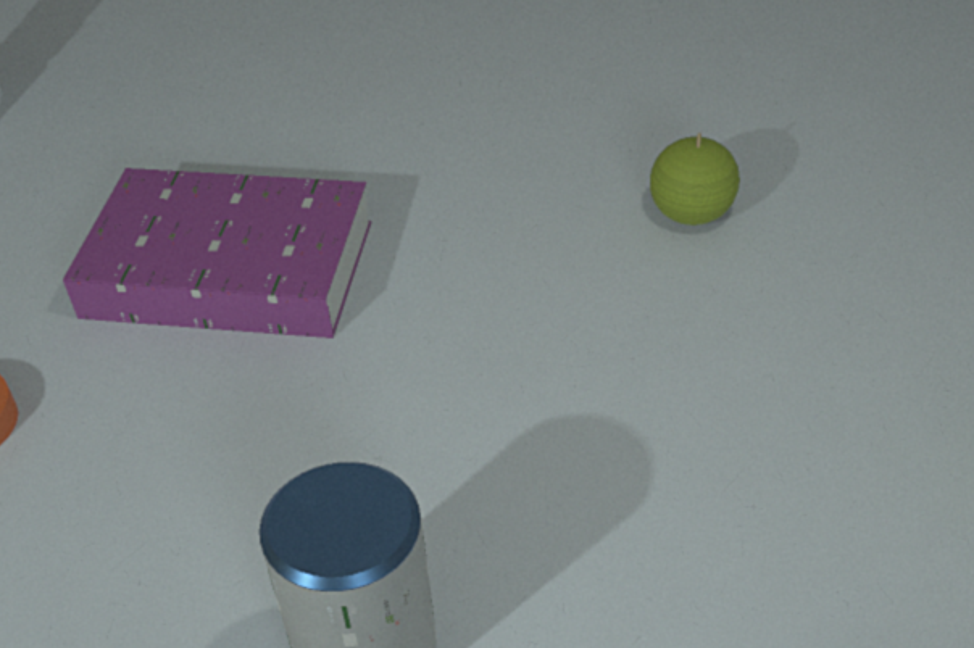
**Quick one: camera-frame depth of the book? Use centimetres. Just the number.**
80.5

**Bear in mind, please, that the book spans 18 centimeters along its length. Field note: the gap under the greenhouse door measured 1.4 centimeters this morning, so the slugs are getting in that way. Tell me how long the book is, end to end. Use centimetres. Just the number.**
18

